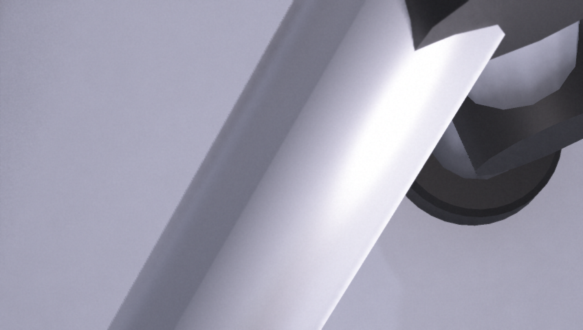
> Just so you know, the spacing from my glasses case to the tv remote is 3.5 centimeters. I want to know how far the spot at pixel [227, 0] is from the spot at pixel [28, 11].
13 centimeters
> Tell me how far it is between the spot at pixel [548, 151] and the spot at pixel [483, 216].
10.4 centimeters
